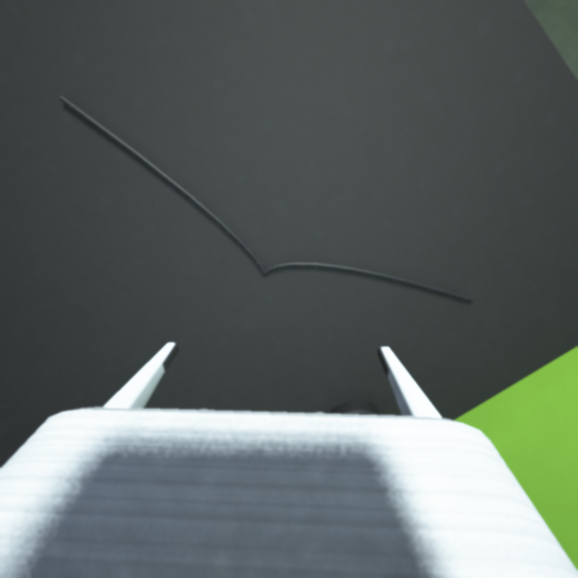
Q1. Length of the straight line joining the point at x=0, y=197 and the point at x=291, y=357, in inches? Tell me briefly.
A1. roughly 14.3in

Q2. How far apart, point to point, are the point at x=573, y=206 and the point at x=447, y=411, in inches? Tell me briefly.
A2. I get 12.6in.

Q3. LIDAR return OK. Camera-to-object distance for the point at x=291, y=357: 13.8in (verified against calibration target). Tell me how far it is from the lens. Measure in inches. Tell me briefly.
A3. The camera is 13.8in from the point at x=291, y=357.

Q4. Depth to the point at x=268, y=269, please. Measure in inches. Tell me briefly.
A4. The depth is 11.1in.

